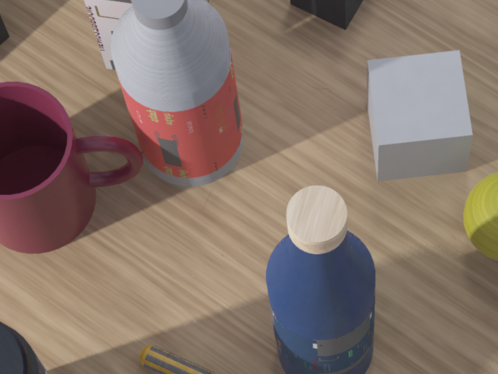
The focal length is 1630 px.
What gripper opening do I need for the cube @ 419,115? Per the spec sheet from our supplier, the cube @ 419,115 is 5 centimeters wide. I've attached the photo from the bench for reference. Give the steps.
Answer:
Physical size = 5.0 cm (as stated)
No estimate is needed, so the answer is 5.0 cm.
